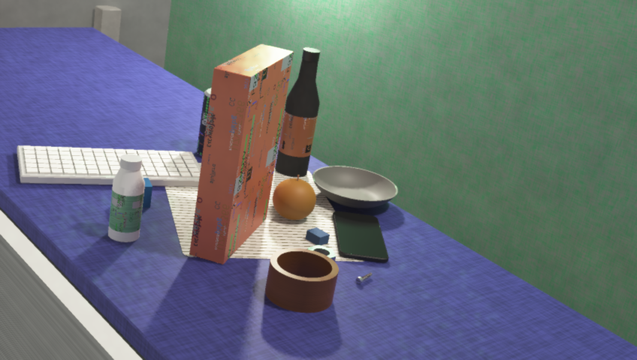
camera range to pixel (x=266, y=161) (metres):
1.35
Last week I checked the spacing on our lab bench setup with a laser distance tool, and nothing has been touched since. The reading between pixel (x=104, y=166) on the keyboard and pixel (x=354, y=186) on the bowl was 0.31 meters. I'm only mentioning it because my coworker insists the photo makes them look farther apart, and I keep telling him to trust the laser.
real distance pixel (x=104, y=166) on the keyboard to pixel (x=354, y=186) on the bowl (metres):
0.31
